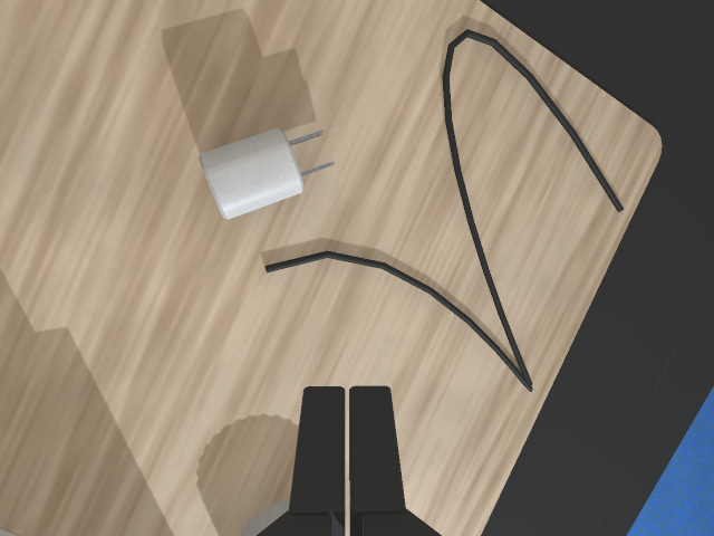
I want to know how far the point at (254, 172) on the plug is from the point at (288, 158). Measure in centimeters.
1.3

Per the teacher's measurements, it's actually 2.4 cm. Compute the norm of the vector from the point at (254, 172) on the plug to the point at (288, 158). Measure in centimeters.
2.4

